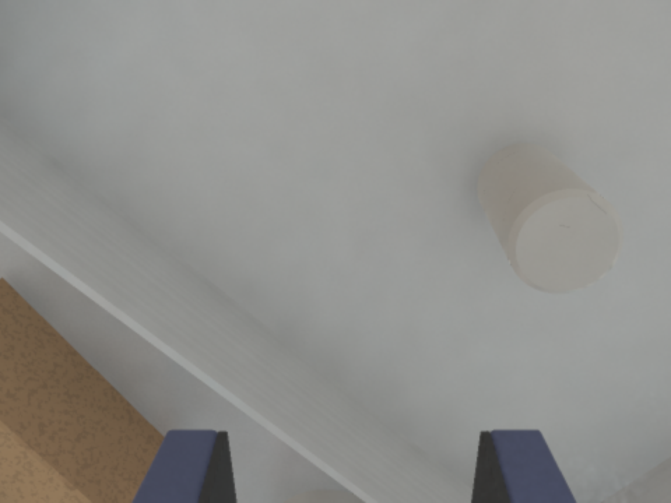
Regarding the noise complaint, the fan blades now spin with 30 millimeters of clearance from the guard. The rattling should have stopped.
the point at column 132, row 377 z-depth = 192 millimeters
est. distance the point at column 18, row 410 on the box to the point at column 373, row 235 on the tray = 108 millimeters
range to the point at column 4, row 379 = 162 millimeters
